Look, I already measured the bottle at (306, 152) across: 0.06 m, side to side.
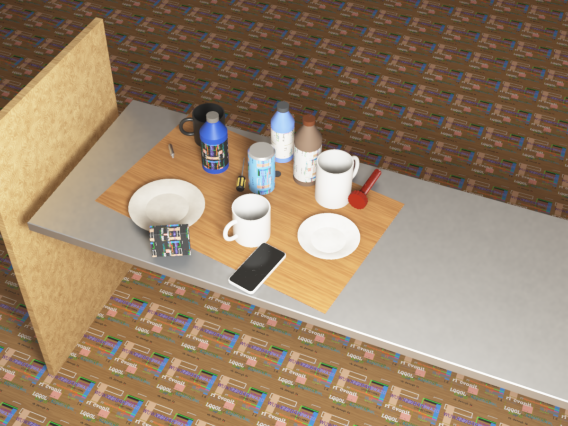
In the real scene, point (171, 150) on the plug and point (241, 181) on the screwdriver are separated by 0.2 m, point to point.
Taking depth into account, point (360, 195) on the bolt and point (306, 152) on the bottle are 0.15 m apart.
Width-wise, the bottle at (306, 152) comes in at 0.06 m.
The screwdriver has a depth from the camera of 1.9 m.
